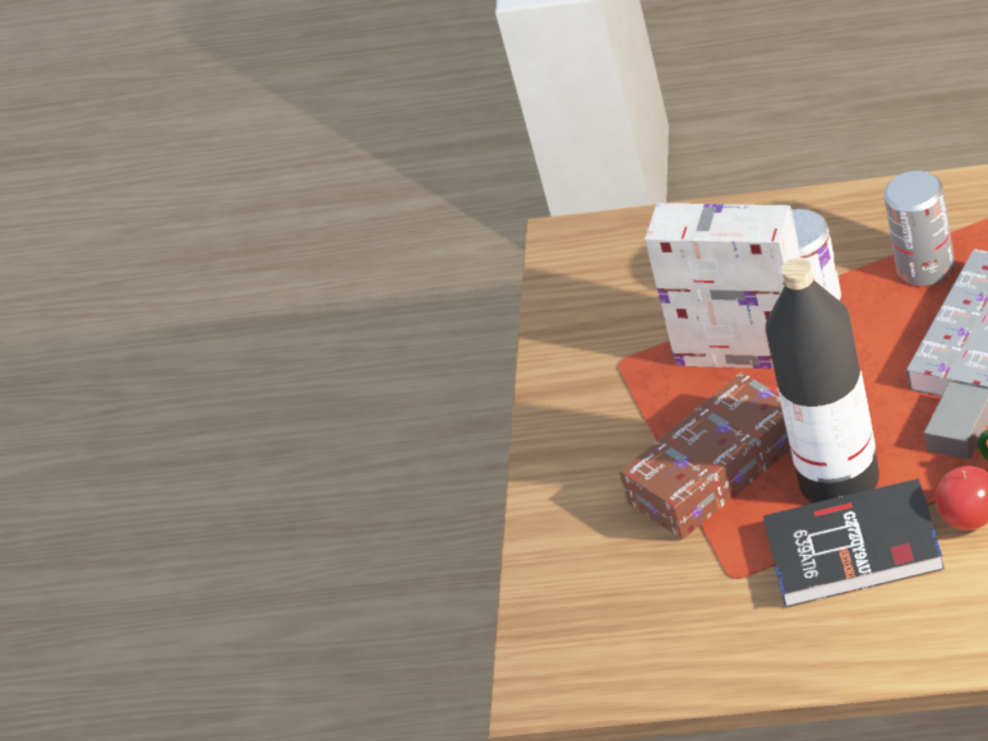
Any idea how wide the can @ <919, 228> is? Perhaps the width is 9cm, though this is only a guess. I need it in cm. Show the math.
Depth ≈ 365.7 cm
Edges: (890, 232), (947, 224)
Size in the image = √((947 − 890)² + (232 − 224)²) = 58 px
Focal length ≈ 3300 px
Actual size = depth × size in the image ÷ focal length = 365.7 × 58 ÷ 3300 = 6.4 cm
